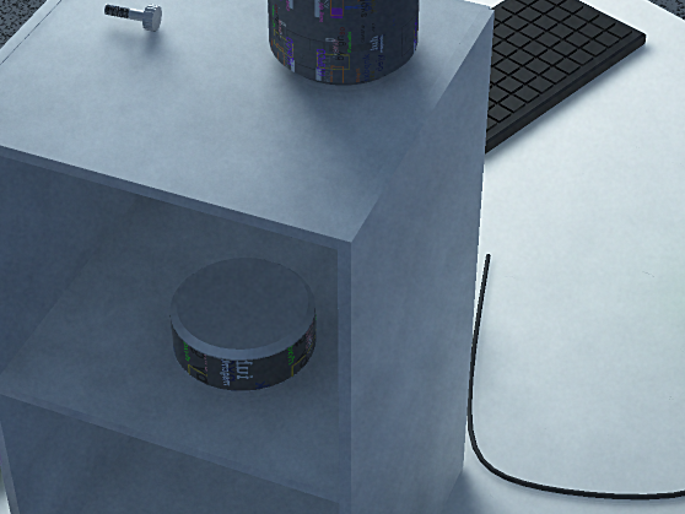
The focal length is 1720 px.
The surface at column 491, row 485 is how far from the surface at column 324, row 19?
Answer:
About 44.8 centimetres.
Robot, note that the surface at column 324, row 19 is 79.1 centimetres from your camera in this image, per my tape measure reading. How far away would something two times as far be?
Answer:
It works out to 158.2 centimetres.
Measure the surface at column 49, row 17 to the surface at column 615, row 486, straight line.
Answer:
I get 47.6 centimetres.
